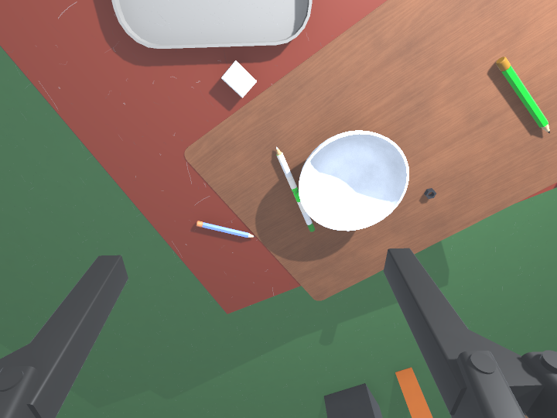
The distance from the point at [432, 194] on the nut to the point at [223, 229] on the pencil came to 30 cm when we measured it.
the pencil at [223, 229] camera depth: 48 cm
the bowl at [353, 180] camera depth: 45 cm
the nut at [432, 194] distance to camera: 47 cm
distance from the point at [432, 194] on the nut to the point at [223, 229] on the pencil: 30 cm
